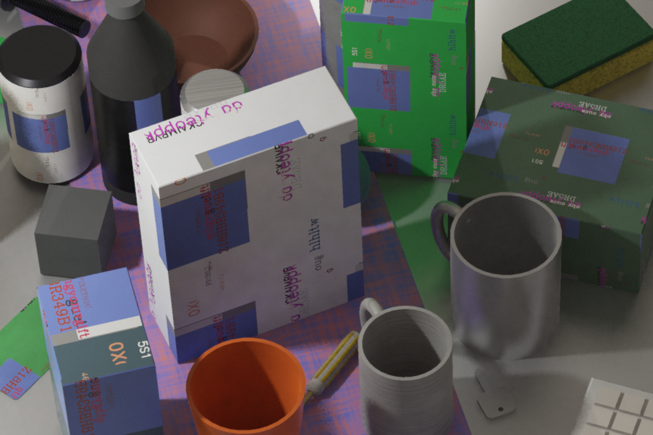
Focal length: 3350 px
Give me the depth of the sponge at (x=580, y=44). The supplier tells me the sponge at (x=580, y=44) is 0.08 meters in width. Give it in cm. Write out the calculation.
Physical span = 8.0 cm (given)
Edge pixels: (558, 6), (598, 87)
Apparent span = sqrt((598 - 558)^2 + (87 - 6)^2) = 90 px
Distance from the camera = focal length * physical span / apparent span = 3350 * 8.0 / 90 = 297.8 cm
